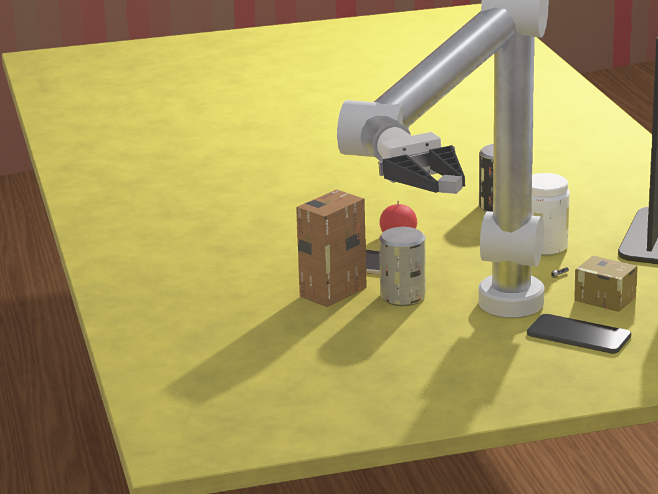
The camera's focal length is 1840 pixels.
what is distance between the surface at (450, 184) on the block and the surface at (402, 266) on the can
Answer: around 0.51 m
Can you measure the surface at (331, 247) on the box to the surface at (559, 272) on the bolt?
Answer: around 0.39 m
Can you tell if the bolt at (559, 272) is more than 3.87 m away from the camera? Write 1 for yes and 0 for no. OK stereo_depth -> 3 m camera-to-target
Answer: 0
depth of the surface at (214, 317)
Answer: around 2.91 m
